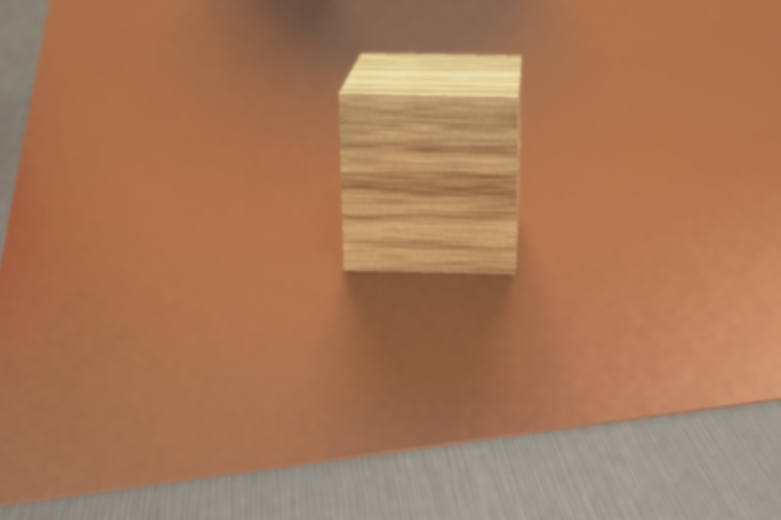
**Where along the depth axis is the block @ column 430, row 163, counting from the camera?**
It's about 23.3 cm away.

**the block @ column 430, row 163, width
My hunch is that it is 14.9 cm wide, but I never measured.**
3.1 cm wide.

